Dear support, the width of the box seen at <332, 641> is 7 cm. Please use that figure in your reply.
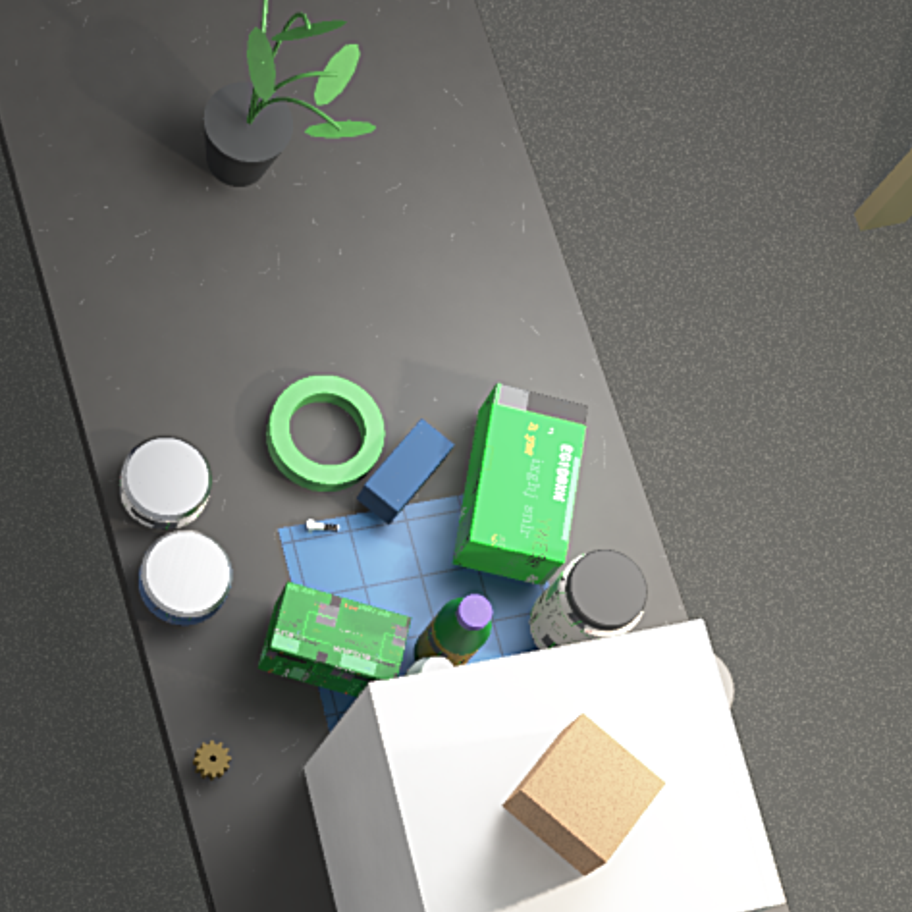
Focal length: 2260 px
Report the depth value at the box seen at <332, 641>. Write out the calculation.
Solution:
Actual size ≈ 7.0 cm, as given
Endpoints: (322, 687), (347, 600)
Size in pixels = √((347 − 322)² + (687 − 600)²) = 91 px
Depth = focal length × actual size ÷ size in pixels = 2260 × 7.0 ÷ 91 = 173.8 cm
